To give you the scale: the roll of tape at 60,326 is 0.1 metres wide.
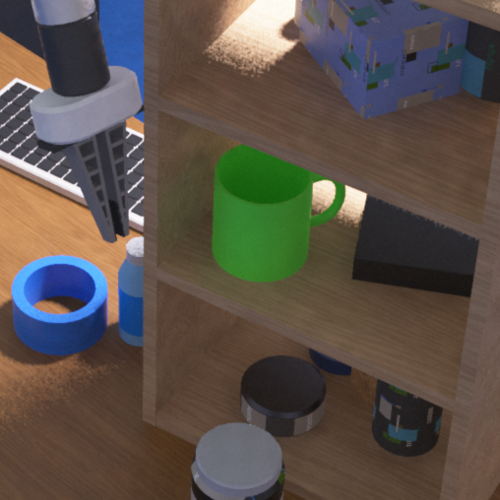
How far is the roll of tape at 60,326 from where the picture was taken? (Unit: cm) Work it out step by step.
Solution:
Actual span = 10.0 cm (given)
Endpoints: (13, 305), (106, 305)
Apparent span = 106 - 13 = 93 px
Focal length ≈ 1930 px
Distance = focal length × actual span / apparent span = 1930 × 10.0 / 93 = 207.5 cm
